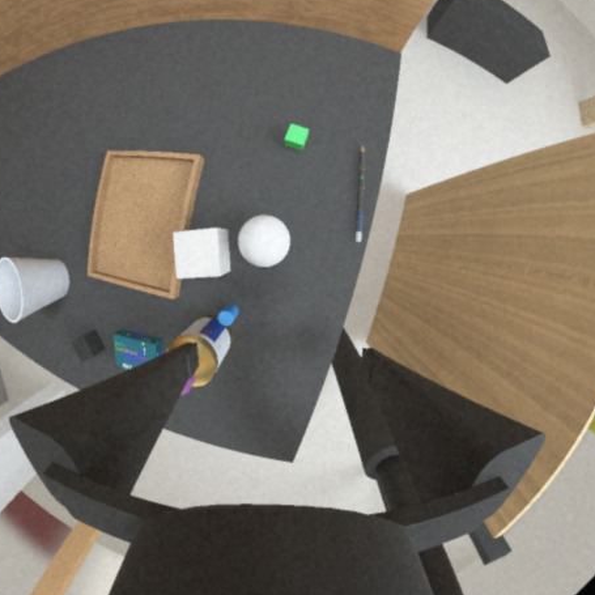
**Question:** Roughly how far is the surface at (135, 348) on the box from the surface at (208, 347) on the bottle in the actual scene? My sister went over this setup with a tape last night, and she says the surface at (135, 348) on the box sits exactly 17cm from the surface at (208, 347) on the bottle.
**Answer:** 17cm

